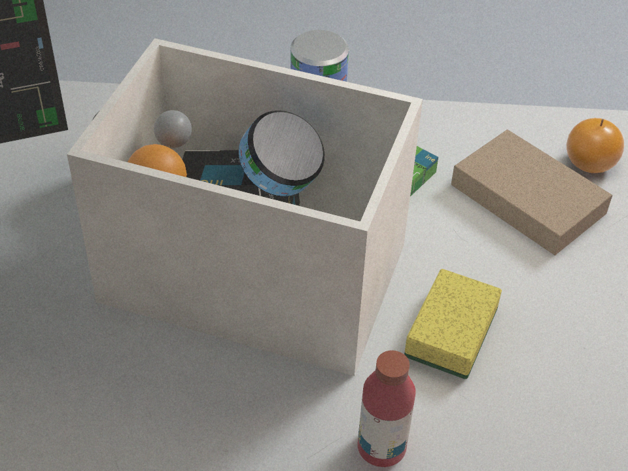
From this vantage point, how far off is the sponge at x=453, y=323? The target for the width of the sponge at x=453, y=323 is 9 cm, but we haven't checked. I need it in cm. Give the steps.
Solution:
Physical size ≈ 7.4 cm
Edge pixels: (421, 309), (485, 336)
Size in the image = √((485 - 421)² + (336 - 309)²) = 69 px
Focal length ≈ 1030 px
Distance from the camera = focal length × physical size / size in the image = 1030 × 7.4 / 69 = 110.5 cm
